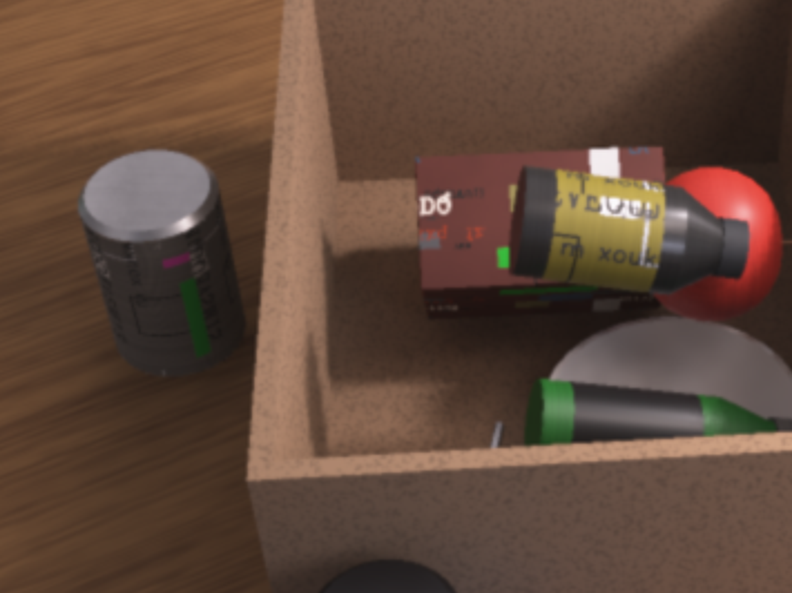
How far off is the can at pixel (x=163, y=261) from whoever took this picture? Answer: about 94.1 cm
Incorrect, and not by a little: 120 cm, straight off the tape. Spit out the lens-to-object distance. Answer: 120 cm
